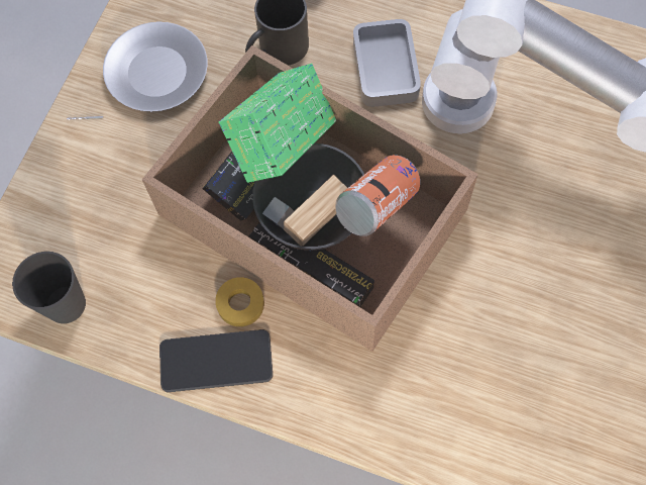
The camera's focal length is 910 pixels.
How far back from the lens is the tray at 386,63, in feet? 4.7 feet
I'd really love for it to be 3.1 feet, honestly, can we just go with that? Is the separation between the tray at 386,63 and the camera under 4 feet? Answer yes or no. no
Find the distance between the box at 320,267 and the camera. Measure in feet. 4.2 feet
